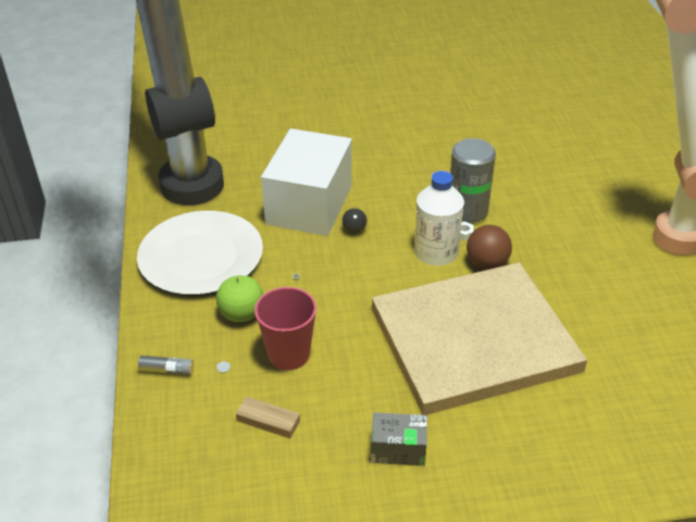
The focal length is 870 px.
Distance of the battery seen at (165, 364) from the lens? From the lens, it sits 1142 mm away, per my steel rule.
1142 mm
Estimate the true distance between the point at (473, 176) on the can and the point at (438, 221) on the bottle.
110 mm
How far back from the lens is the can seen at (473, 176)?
1310 mm
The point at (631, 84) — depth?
1681 mm
